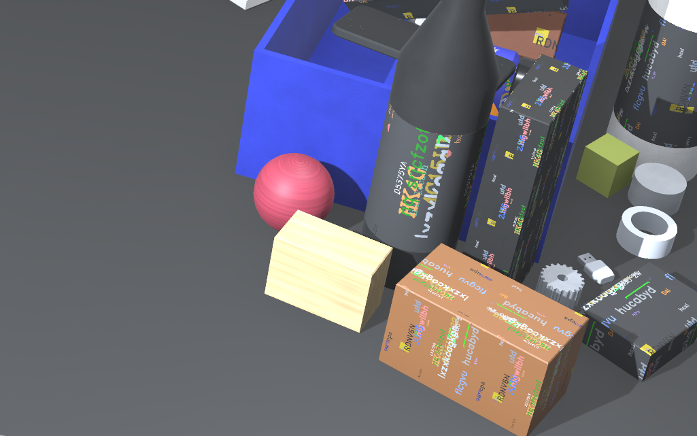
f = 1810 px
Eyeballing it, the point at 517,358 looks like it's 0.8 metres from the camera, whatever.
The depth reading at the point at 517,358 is 1.3 metres.
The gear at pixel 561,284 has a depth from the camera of 1.4 metres.
